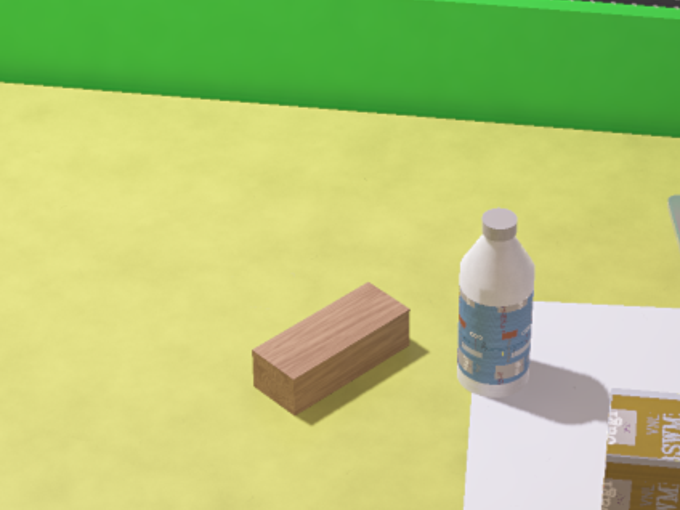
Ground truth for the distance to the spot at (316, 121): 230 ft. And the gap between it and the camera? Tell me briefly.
I think there's been a mix-up: it looks like 7.5 ft, not 230 ft.
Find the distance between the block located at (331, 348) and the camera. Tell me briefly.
It's about 6.3 ft away.
